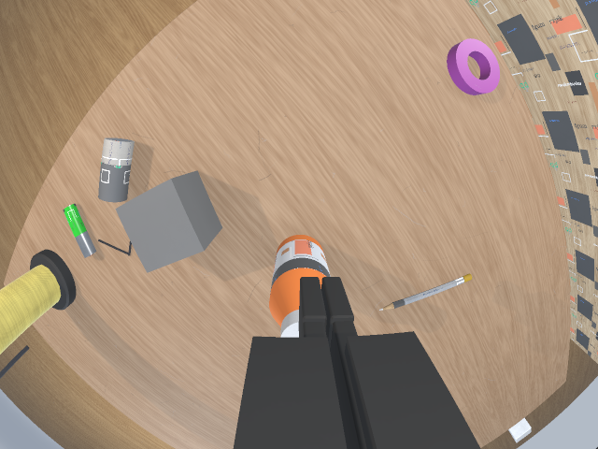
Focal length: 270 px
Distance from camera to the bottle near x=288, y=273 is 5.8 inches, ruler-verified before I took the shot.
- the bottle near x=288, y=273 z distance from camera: 5.8 inches.
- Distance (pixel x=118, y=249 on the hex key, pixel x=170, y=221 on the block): 3.9 inches.
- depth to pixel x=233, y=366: 9.6 inches.
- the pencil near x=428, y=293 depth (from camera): 8.6 inches.
